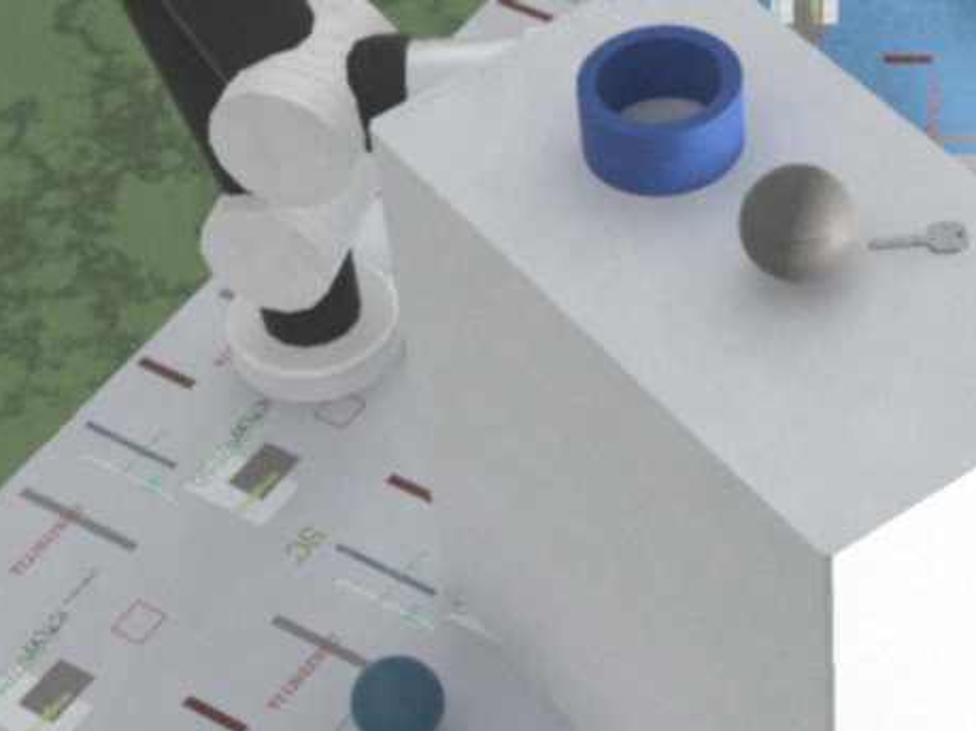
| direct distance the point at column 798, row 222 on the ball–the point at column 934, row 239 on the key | 0.1 m |
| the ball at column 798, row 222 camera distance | 1.7 m |
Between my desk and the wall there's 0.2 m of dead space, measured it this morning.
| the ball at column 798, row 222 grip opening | 0.07 m |
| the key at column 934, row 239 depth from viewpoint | 1.76 m |
